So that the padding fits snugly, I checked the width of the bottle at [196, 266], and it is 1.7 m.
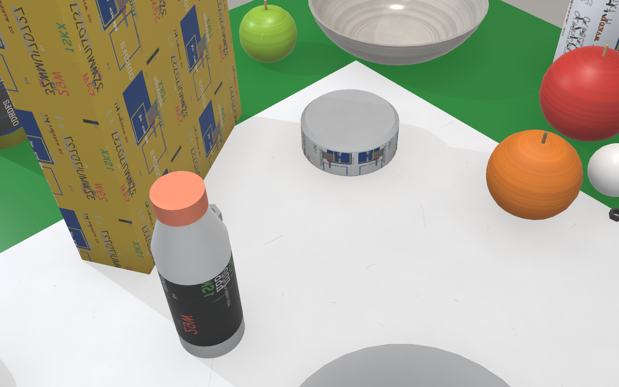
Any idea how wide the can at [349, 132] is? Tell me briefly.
Approximately 3.2 inches.
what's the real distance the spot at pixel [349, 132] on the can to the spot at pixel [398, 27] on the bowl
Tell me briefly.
Close to 9 inches.
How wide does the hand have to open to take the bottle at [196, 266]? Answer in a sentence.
Roughly 1.7 inches. The 1.7 m figure must have the wrong number or unit.
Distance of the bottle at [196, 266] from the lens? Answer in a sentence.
I'd say 14.1 inches.
